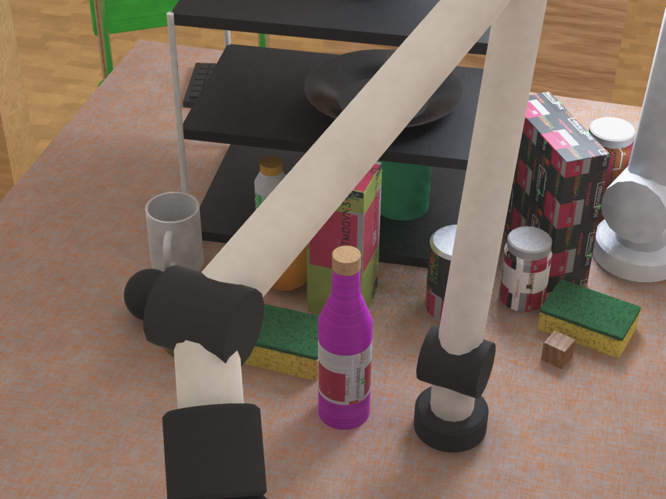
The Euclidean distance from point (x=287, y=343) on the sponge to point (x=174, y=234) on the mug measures 0.23 m.
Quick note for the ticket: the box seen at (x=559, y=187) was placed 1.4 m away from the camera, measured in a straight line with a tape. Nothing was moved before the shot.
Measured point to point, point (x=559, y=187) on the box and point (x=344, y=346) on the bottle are 0.36 m apart.
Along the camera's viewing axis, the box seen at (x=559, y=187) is 1.4 m out.
